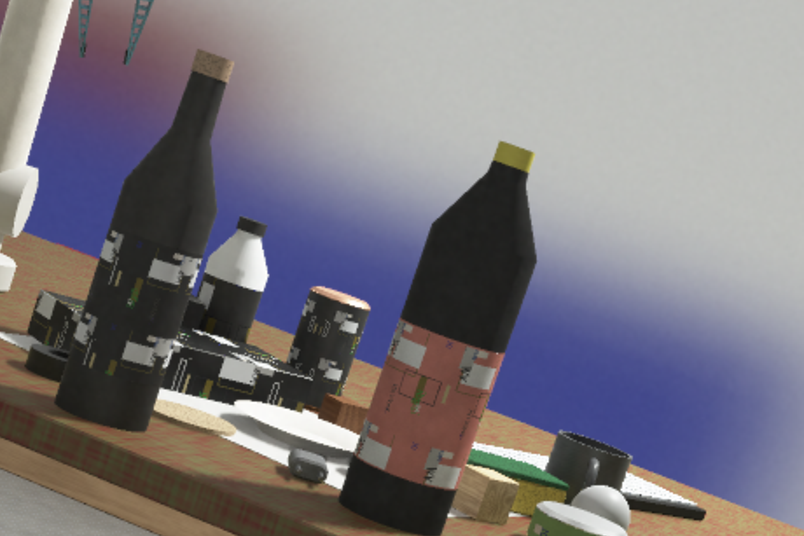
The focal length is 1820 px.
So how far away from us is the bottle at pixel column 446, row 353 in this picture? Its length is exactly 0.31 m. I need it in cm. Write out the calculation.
True size ~ 31.0 cm (your figure)
Edges: (386, 523), (517, 148)
Size in pixels = sqrt((517 - 386)**2 + (523 - 148)**2) = 397 px
Distance = focal length * true size / size in pixels = 1820 * 31.0 / 397 = 142.1 cm
